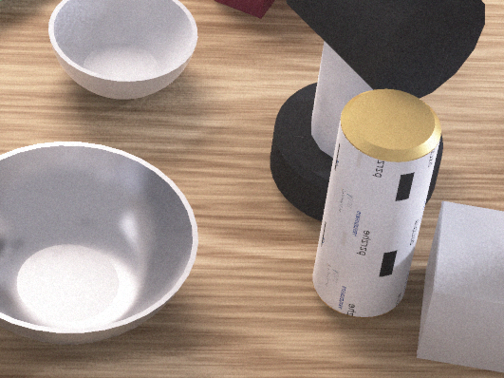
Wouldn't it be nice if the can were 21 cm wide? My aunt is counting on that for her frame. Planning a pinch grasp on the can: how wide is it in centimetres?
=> 5 cm
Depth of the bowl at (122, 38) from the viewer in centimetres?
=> 118 cm
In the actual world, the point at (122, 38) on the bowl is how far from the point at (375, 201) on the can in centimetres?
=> 27 cm
